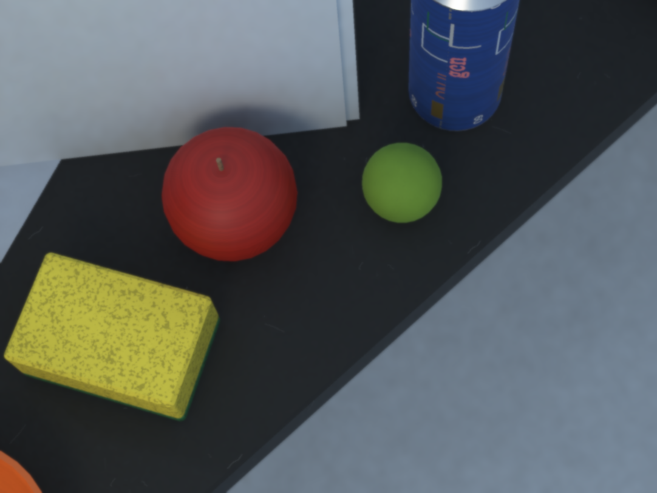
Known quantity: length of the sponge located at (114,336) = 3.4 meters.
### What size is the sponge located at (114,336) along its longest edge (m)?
3.4 meters can't be right. It looks like about 0.095 meters.

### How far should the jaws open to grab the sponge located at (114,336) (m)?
0.063 meters

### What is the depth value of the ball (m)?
0.597 meters

